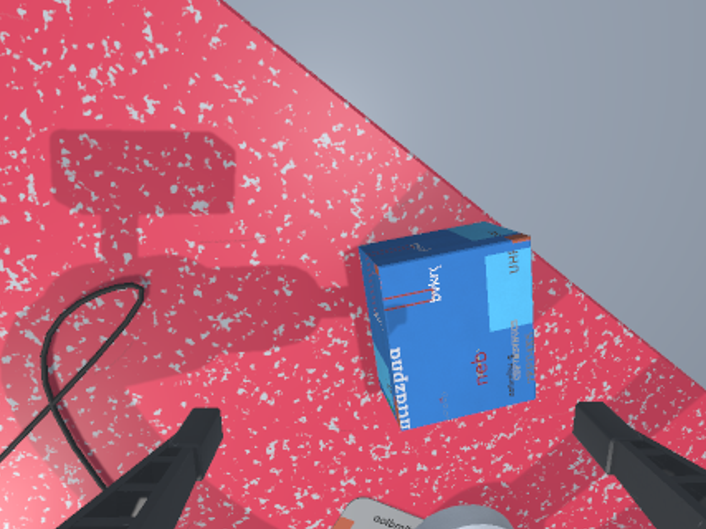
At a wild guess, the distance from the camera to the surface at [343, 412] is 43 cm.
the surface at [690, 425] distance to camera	32 cm
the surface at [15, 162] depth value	22 cm
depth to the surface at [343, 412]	27 cm
